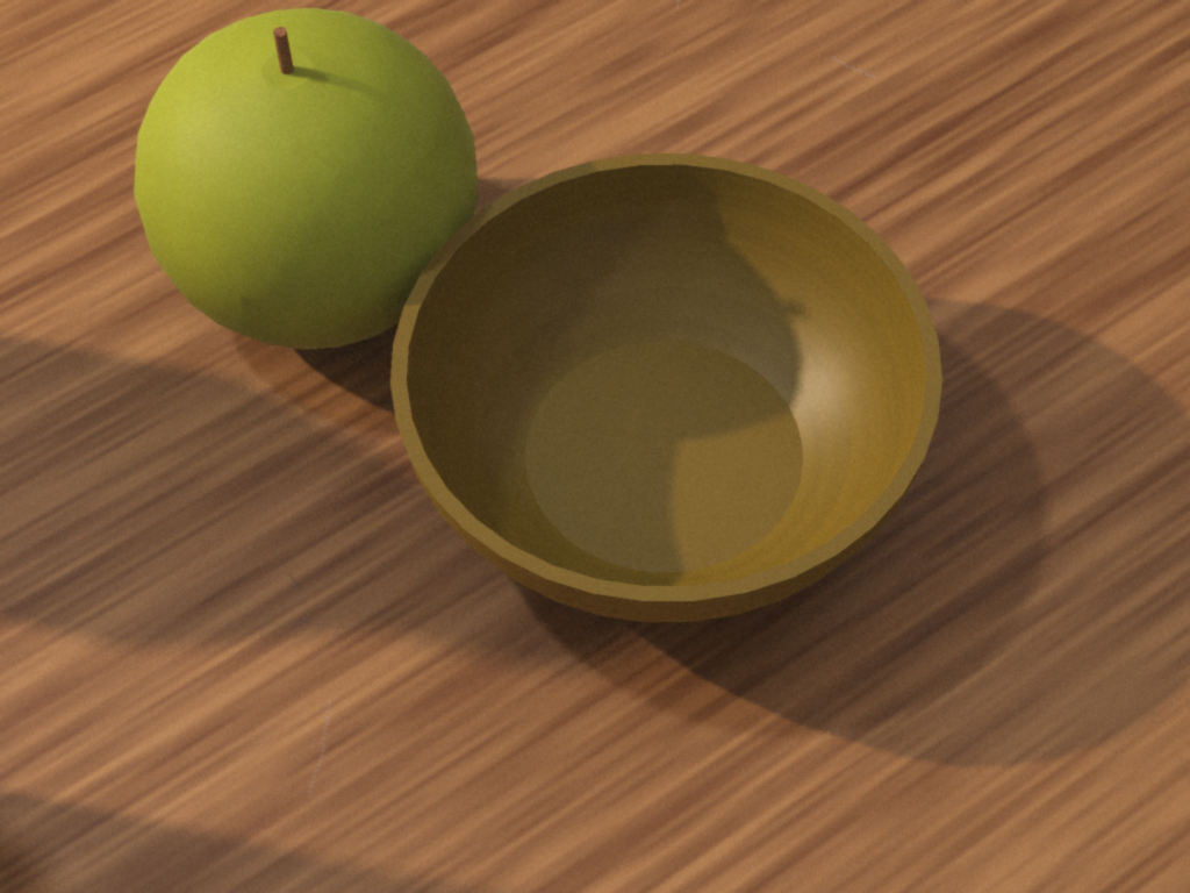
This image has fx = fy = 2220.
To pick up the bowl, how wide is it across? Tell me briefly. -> 10.2 centimeters wide.
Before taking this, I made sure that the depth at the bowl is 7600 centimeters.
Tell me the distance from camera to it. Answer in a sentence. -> I think there's been a mix-up: it looks like 45 centimeters, not 7600 centimeters.
